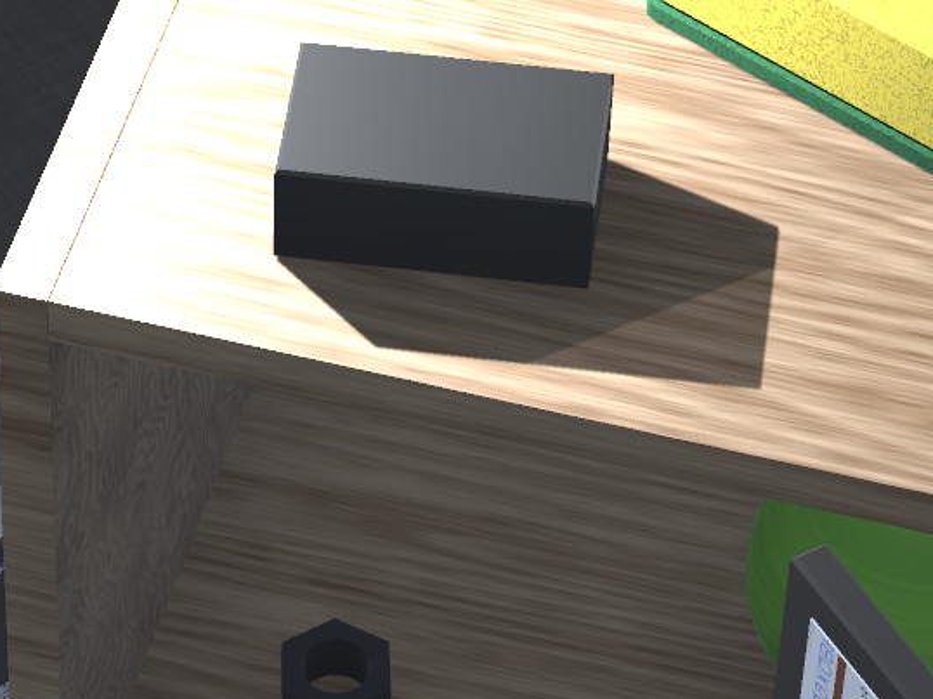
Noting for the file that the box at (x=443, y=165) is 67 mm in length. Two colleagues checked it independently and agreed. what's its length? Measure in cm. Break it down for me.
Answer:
Actual size ≈ 6.7 cm (given)
There's nothing to calculate: the length is 6.7 cm.
